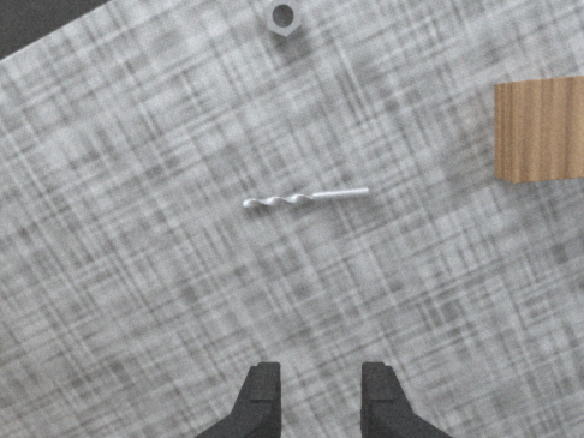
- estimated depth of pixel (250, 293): 33.8 cm
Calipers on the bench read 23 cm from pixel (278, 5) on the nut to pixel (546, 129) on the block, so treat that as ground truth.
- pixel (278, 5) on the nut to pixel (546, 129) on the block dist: 23 cm
